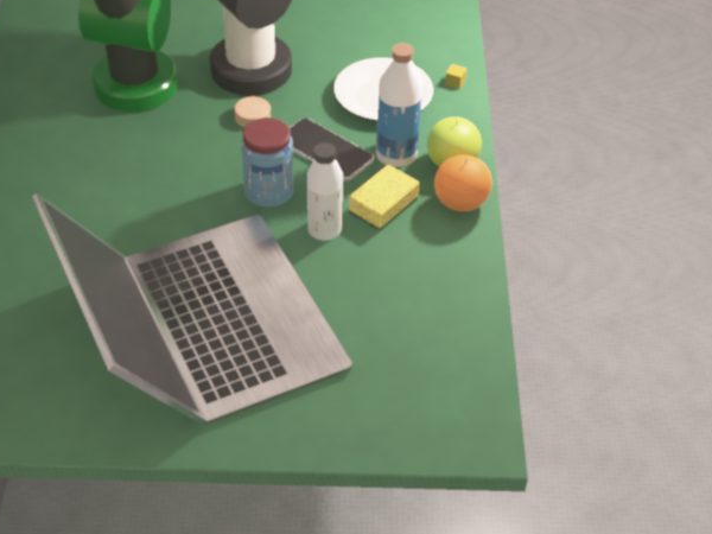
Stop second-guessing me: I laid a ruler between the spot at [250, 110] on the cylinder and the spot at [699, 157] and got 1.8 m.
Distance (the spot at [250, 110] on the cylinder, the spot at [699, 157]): 1.8 m.
